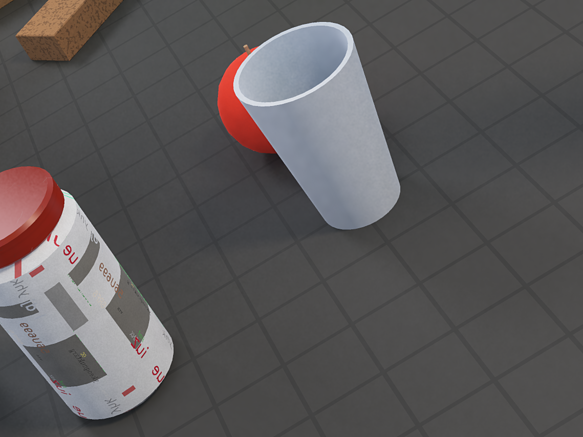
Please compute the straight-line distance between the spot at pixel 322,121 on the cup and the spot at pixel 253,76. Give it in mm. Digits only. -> 58
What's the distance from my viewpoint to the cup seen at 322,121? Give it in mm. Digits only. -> 625
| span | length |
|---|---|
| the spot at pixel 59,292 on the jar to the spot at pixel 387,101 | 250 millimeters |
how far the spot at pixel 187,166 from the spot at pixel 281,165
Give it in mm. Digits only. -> 70
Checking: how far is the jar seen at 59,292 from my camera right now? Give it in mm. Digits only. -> 557
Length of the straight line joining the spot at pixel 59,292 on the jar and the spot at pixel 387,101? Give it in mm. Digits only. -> 250
